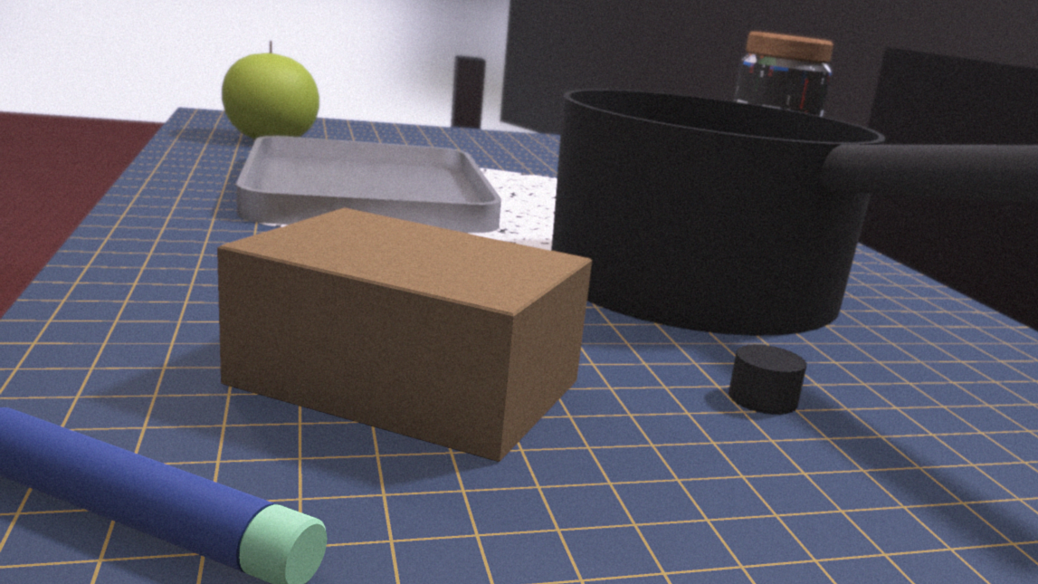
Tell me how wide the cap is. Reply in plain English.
Around 2.7 cm across.
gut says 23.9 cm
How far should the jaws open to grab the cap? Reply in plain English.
Around 2.7 cm across.
